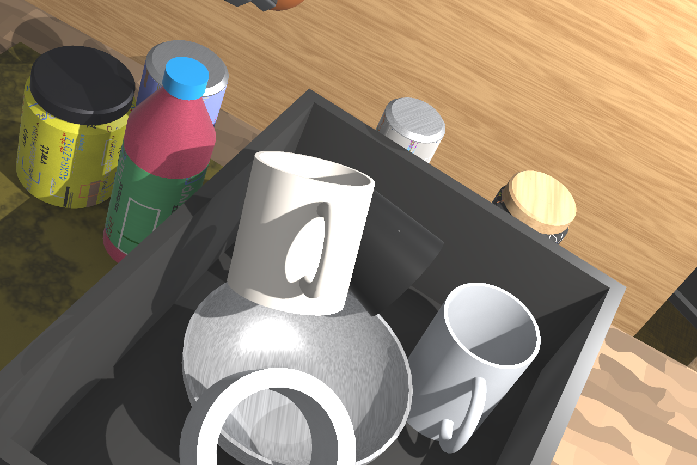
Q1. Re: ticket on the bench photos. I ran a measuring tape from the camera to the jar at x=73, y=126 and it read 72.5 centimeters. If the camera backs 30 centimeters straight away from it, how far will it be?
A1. 102.5 centimeters

